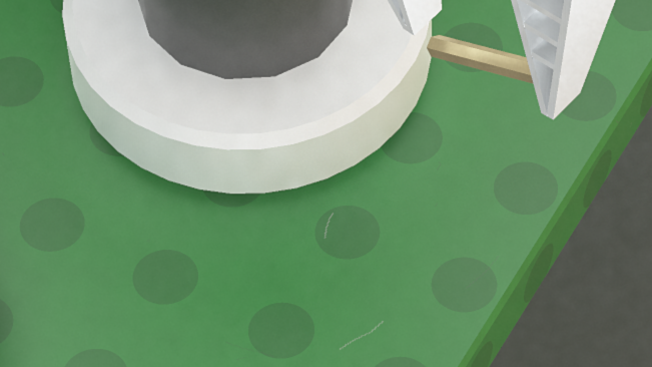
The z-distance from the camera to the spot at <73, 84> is 46 inches.
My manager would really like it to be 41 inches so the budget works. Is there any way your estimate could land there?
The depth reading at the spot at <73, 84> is 46 inches.
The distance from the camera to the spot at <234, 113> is 44 inches.
